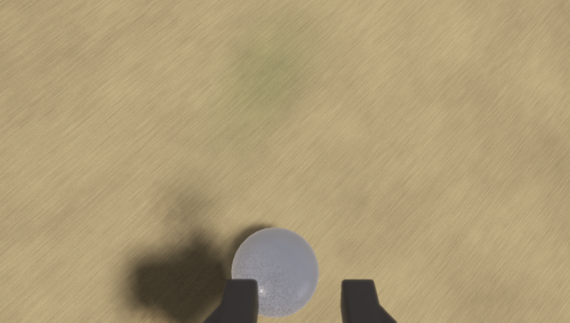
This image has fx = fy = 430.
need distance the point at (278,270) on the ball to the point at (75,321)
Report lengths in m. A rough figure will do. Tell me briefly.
Estimated: 0.1 m.
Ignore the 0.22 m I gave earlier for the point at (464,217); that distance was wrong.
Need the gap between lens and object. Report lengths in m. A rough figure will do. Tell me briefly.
The depth is 0.24 m.
